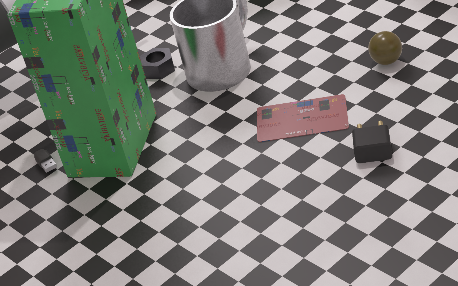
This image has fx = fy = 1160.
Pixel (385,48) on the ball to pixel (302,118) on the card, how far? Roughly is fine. Roughly 0.11 m.
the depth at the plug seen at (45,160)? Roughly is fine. Estimated at 1.11 m.
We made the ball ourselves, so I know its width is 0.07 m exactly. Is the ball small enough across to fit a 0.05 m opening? No
